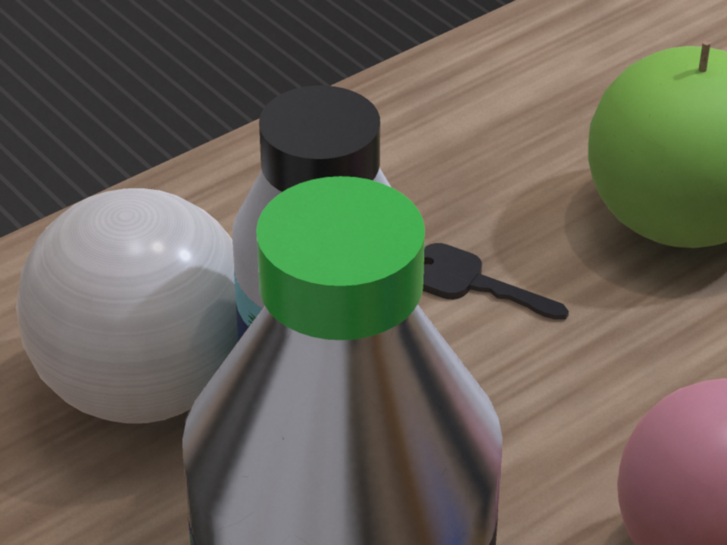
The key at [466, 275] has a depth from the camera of 587 mm.
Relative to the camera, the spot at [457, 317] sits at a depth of 577 mm.
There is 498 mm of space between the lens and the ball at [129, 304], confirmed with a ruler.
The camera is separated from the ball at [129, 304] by 498 mm.
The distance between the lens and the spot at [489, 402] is 374 mm.
